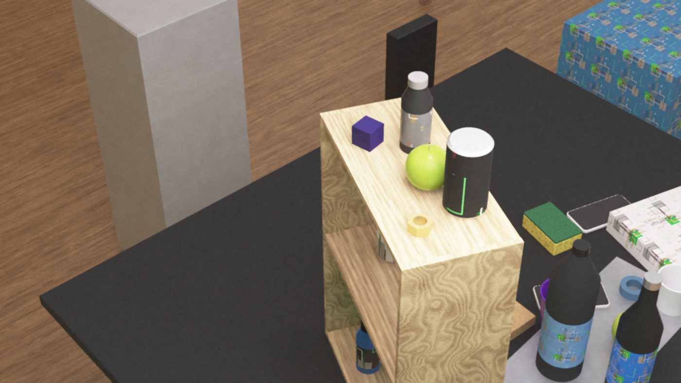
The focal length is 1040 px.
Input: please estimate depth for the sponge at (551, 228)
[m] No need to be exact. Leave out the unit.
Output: 2.2
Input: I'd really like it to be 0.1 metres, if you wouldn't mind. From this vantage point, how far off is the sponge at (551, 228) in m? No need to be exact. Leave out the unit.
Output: 2.2
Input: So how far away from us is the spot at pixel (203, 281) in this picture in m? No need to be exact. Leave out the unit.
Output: 2.2
